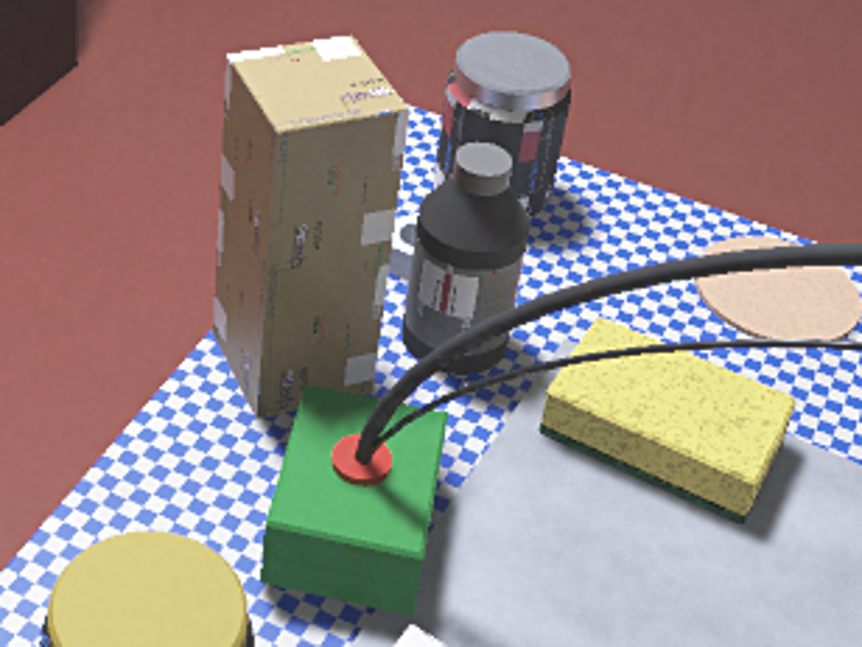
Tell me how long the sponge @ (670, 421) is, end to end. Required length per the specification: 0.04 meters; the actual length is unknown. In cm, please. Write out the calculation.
Distance ≈ 80.5 cm
Endpoints: (564, 368), (770, 463)
Size in the image = sqrt((770 - 564)^2 + (463 - 368)^2) = 227 px
Focal length ≈ 1570 px
Physical size = distance * size in the image / focal length = 80.5 * 227 / 1570 = 11.6 cm
